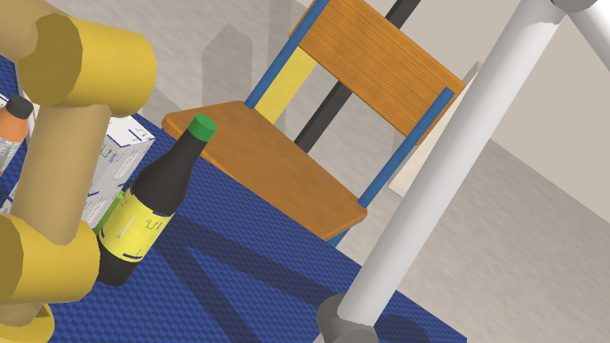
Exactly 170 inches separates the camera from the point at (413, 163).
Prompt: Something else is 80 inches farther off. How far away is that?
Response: 250 inches

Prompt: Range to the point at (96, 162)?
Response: About 42.4 inches

